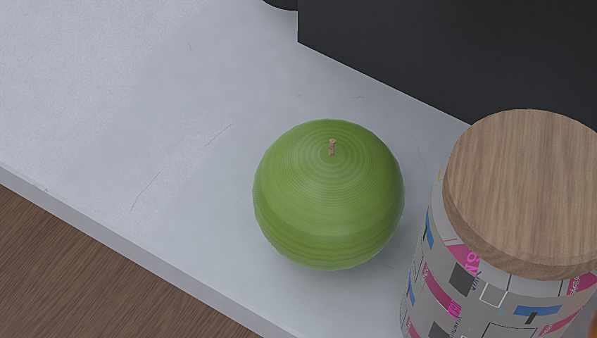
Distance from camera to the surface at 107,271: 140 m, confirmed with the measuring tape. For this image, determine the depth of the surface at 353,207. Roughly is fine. 34 cm
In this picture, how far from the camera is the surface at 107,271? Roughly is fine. About 138 cm, going by the photo. Is 140 m a typo?
